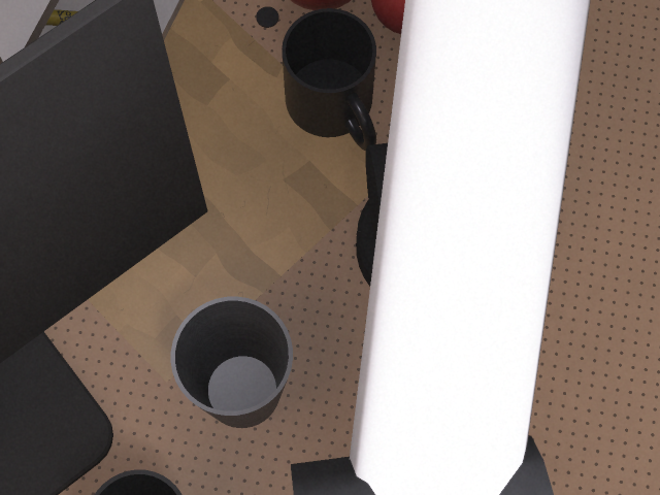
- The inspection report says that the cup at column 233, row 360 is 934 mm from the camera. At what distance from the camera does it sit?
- 934 mm.
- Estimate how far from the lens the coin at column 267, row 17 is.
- 1033 mm.
